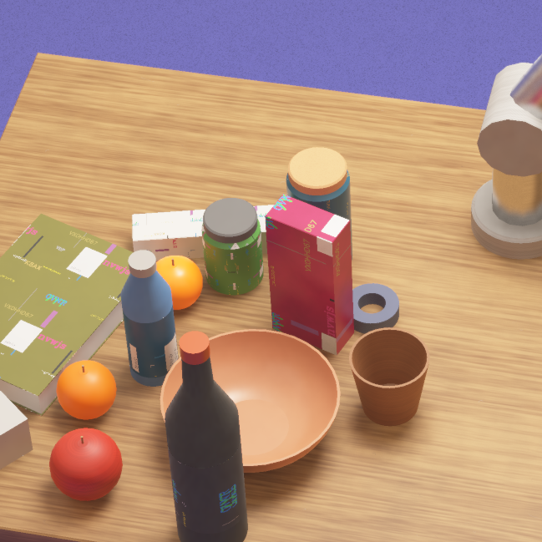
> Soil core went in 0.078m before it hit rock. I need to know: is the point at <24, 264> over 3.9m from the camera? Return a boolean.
false
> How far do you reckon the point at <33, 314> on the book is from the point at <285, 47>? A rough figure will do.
around 1.3m
